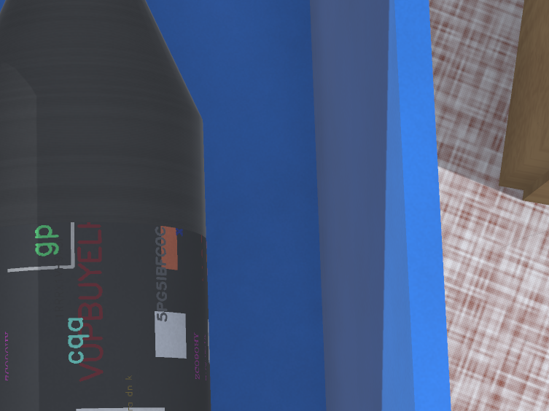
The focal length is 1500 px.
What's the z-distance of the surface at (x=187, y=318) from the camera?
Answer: 0.422 m or so.
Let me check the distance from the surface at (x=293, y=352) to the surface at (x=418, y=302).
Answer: Looks like 0.167 m.
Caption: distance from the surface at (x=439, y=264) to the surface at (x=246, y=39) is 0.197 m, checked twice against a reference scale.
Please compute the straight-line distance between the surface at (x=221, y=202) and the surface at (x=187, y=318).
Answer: I get 0.076 m.
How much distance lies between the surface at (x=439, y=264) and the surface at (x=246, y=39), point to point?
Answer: Based on your figure, 0.197 m.
